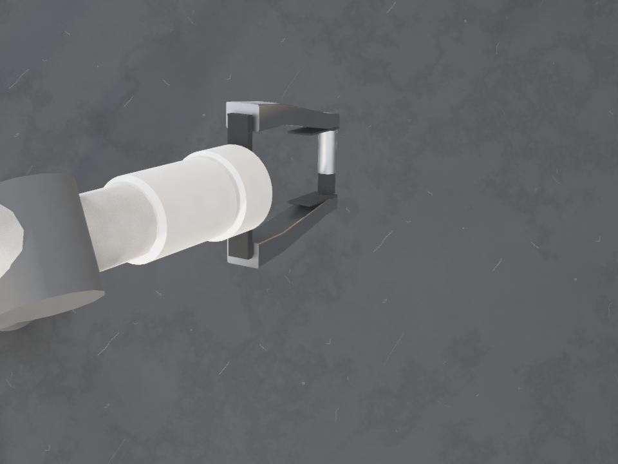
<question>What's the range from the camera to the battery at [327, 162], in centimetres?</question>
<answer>72.2</answer>
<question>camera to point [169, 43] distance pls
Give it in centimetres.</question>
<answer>88.8</answer>
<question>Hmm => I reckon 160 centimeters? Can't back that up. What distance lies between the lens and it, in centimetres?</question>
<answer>88.8</answer>
